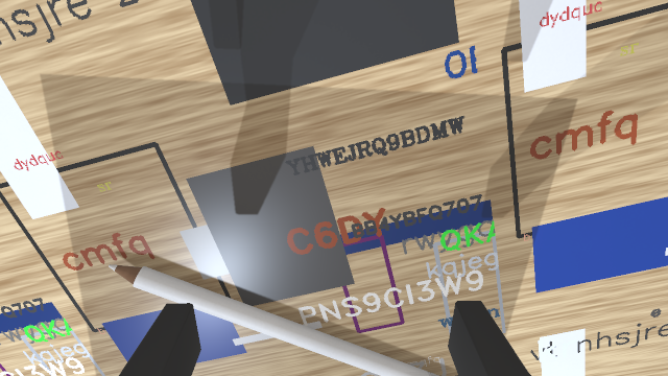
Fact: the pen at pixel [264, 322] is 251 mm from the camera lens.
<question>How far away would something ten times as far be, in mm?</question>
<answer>Going by the figure you gave, it's 2510 mm.</answer>
